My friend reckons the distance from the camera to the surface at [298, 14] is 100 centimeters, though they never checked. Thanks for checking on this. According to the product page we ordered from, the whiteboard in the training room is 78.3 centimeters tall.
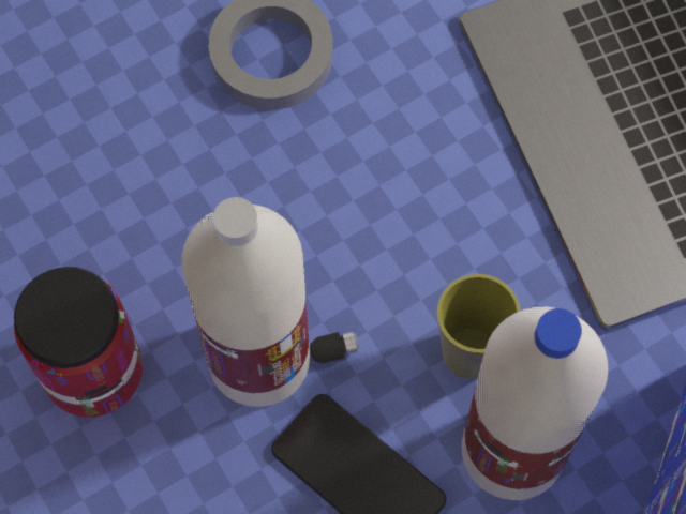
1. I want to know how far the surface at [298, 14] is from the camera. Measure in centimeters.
around 147.1 centimeters
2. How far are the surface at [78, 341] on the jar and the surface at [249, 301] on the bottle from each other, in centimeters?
around 16.9 centimeters
